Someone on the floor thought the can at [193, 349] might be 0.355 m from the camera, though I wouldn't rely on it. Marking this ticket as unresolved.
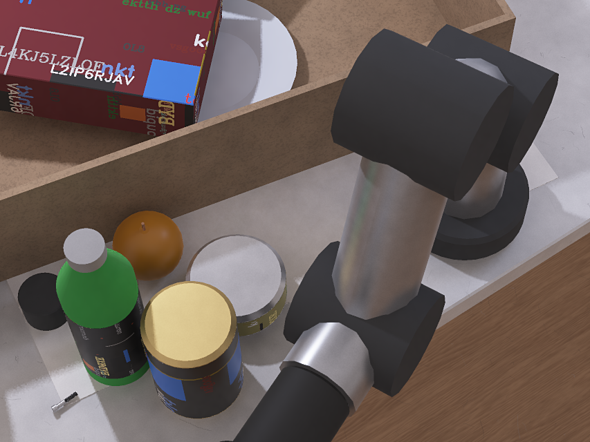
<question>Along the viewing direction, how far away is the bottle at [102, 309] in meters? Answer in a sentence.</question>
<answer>Measured from the camera, the bottle at [102, 309] is 0.989 meters away.</answer>
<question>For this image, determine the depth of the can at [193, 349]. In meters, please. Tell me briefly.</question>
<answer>The can at [193, 349] sits 0.998 meters from the camera.</answer>
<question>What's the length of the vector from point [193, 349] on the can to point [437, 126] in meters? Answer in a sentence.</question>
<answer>From point [193, 349] on the can to point [437, 126] it is 0.274 meters.</answer>
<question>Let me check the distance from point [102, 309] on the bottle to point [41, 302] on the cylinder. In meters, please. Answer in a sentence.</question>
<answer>The vector from point [102, 309] on the bottle to point [41, 302] on the cylinder has a length of 0.14 meters.</answer>
